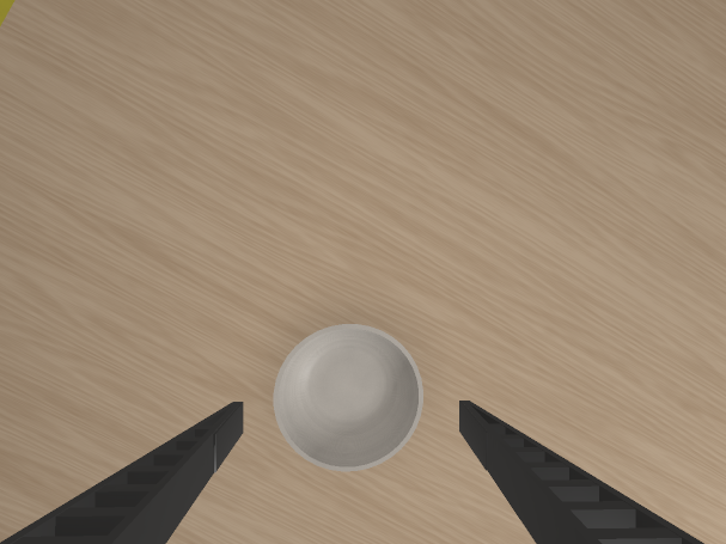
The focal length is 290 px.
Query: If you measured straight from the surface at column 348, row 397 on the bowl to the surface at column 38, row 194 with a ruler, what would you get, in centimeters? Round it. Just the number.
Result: 25
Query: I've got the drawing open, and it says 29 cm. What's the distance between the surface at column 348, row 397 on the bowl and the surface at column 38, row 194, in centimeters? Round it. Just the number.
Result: 29
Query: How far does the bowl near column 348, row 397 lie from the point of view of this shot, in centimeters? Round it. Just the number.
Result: 24
